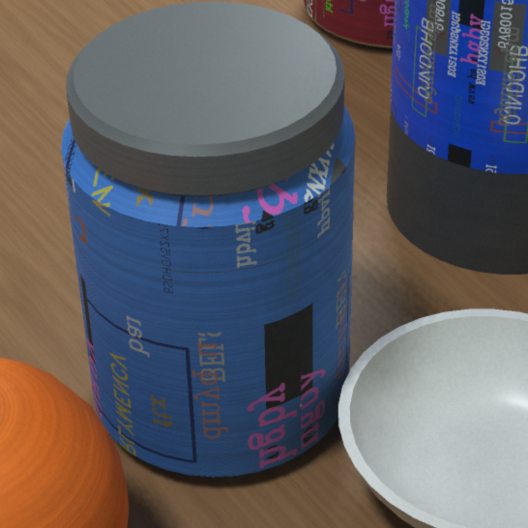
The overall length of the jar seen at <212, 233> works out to 4.9 inches.
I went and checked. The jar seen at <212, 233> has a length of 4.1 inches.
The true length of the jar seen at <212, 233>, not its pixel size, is 4.1 inches.
